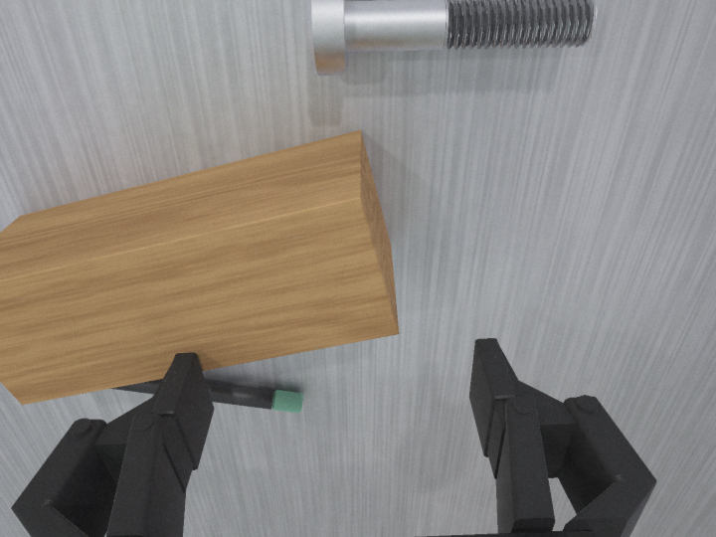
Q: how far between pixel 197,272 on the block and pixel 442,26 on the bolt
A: Around 8.6 cm.
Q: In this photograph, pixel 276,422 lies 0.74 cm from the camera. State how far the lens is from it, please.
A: That 0.74 cm doesn't fit this picture. I'd estimate 23.1 cm.
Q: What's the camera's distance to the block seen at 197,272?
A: 12.7 cm from the camera.
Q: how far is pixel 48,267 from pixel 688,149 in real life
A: Somewhere around 18.9 cm.
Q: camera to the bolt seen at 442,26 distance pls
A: 12.2 cm.
